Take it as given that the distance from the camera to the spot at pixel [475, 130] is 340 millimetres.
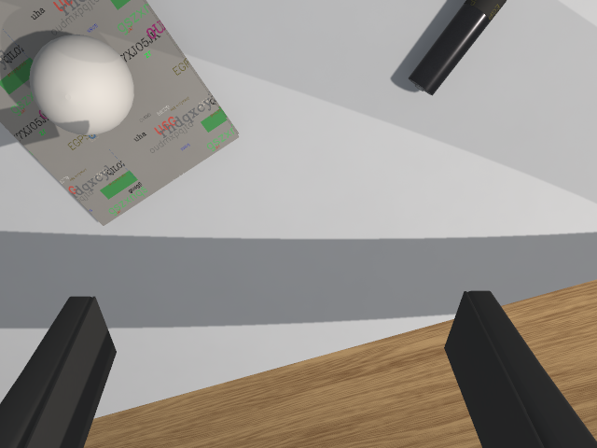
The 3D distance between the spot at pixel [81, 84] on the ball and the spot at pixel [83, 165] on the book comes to 92 millimetres.
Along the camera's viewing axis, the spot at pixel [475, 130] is 340 millimetres out.
